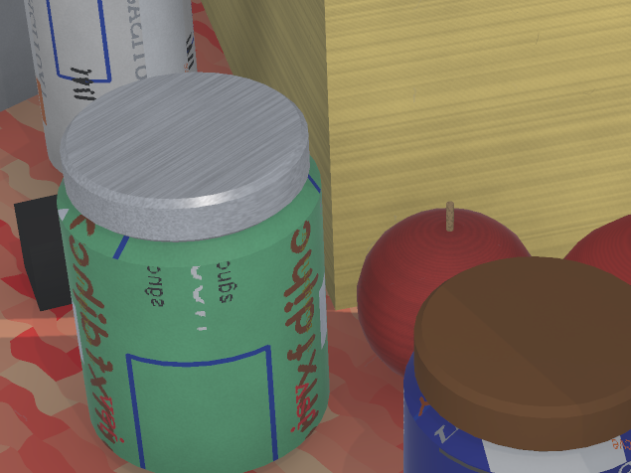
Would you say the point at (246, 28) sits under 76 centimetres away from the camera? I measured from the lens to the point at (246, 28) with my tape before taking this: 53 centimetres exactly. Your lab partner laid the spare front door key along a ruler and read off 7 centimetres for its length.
yes
